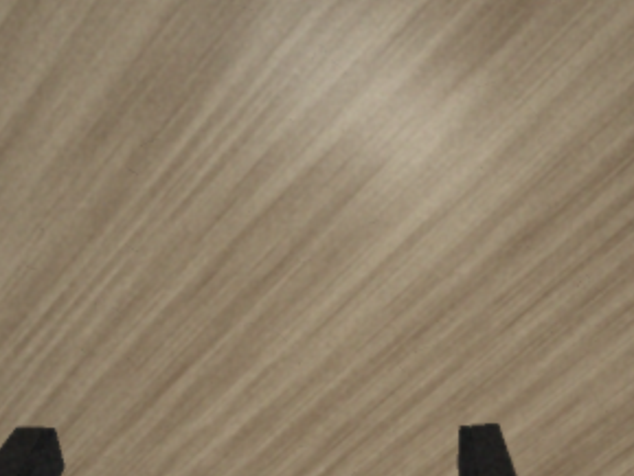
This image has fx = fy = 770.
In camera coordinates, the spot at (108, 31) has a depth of 12.6 inches.
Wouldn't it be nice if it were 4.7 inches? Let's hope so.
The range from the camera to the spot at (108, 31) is 12.6 inches.
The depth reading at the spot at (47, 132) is 13.5 inches.
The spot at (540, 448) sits 16.1 inches from the camera.
